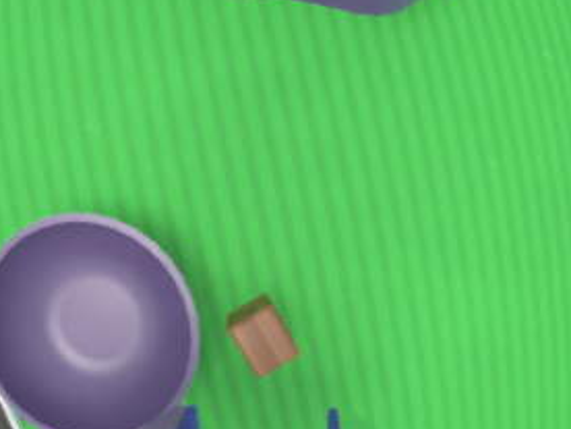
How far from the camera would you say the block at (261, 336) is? In camera coordinates, the block at (261, 336) has a depth of 18 cm.
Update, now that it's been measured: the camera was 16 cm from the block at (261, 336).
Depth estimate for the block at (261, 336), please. Measured from the camera, the block at (261, 336) is 16 cm away.
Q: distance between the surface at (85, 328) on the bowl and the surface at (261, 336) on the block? Taking depth into account, the surface at (85, 328) on the bowl and the surface at (261, 336) on the block are 7 cm apart.
